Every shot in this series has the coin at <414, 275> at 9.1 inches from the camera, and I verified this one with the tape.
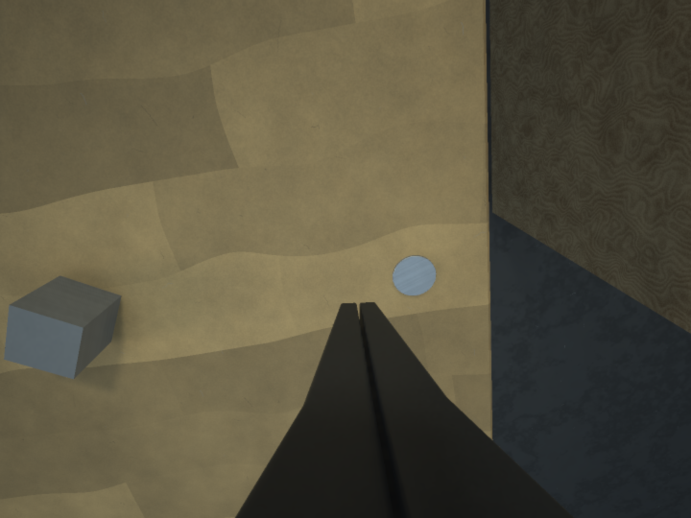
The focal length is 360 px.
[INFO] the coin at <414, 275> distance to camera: 9.1 inches.
